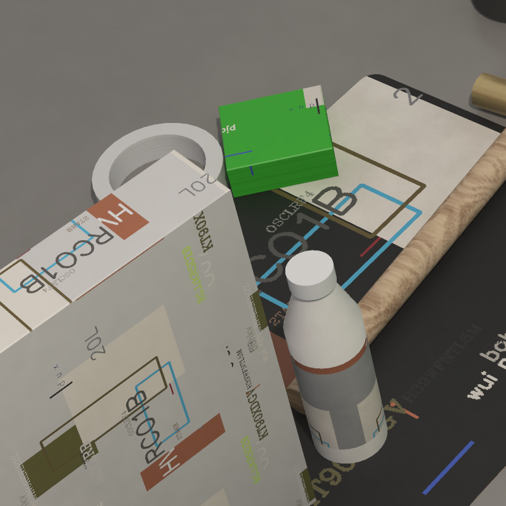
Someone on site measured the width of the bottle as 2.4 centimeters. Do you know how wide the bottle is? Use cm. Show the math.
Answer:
Physical span = 2.4 cm, as given
No estimate is needed, so the answer is 2.4 cm.
